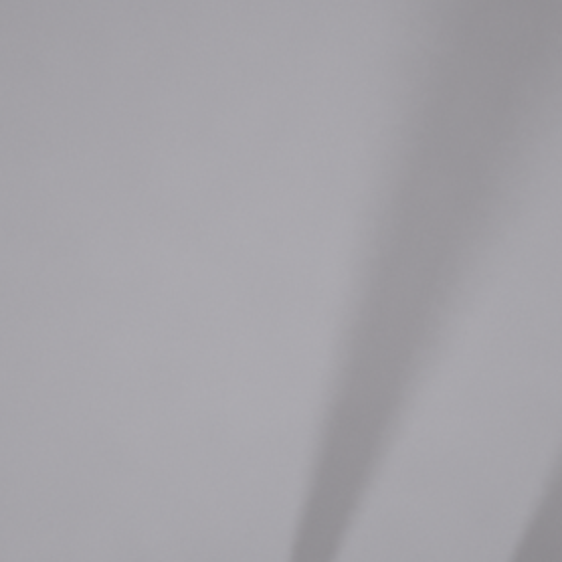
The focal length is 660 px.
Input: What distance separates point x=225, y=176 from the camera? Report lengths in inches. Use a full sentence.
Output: The range from the camera to point x=225, y=176 is 5.2 inches.
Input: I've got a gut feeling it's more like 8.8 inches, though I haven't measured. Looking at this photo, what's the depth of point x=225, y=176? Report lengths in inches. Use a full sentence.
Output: Point x=225, y=176 sits 5.2 inches from the camera.
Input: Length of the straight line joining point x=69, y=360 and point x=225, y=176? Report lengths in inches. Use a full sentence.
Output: The segment joining point x=69, y=360 and point x=225, y=176 has a length of 1.8 inches.
